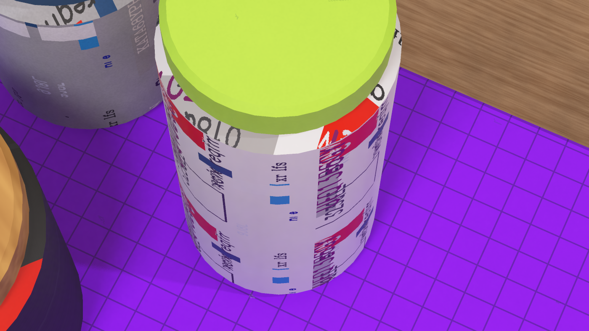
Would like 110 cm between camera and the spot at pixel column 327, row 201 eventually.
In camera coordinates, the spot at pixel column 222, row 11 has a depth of 36.4 cm.
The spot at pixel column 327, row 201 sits 41.3 cm from the camera.
